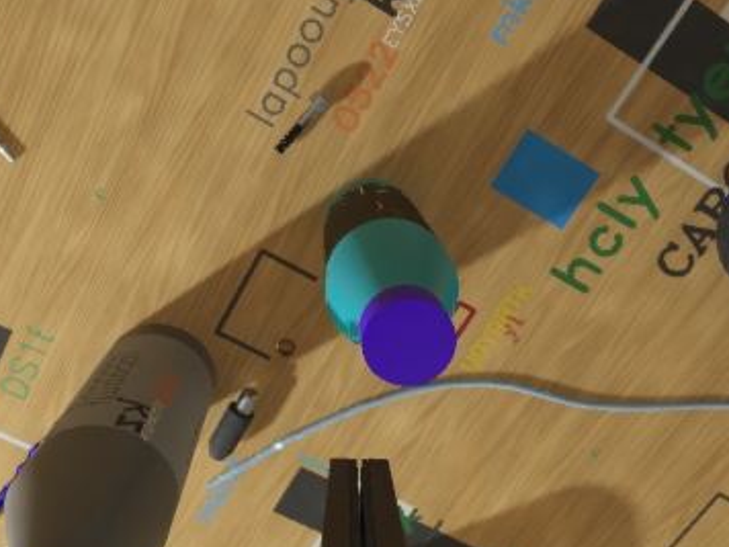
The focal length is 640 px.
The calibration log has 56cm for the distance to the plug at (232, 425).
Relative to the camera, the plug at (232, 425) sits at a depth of 56cm.
